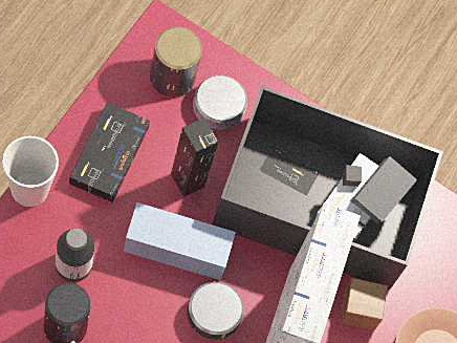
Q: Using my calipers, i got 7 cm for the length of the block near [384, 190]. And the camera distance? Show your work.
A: Physical size ≈ 7.0 cm (as stated)
Edges: (365, 212), (402, 168)
Apparent size = √((402 - 365)² + (212 - 168)²) = 57 px
Focal length ≈ 1600 px
Distance from the camera = focal length × physical size / apparent size = 1600 × 7.0 / 57 = 196.5 cm
